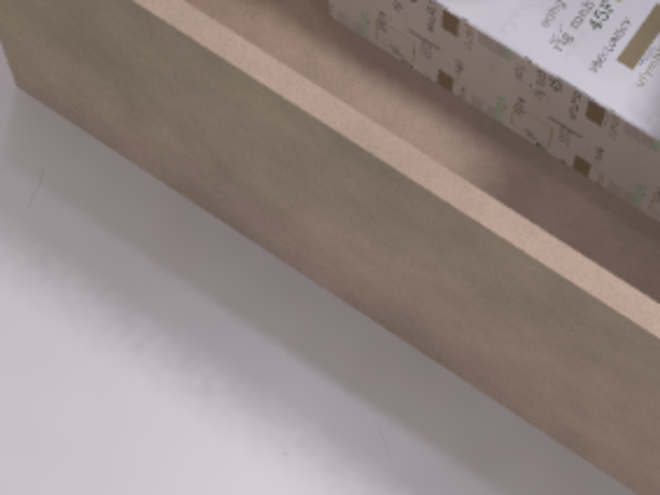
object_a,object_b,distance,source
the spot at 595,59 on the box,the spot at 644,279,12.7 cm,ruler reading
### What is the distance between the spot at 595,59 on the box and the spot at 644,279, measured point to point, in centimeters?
12.7 cm

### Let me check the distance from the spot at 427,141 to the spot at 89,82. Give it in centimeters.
18.8 cm

